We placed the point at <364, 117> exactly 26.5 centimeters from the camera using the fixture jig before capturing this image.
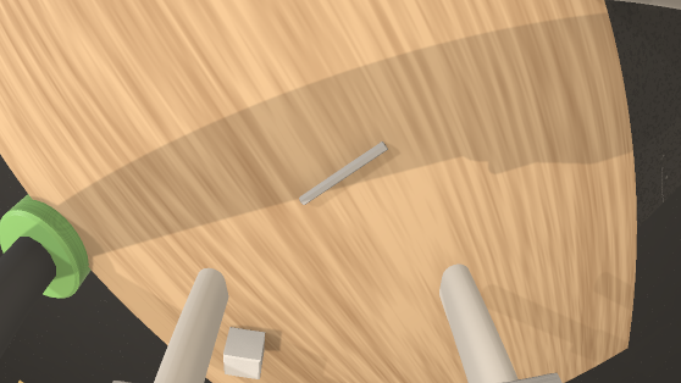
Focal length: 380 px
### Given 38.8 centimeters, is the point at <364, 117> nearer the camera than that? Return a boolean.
true

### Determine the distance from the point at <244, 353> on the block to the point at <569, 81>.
Straight line: 37.4 centimeters.

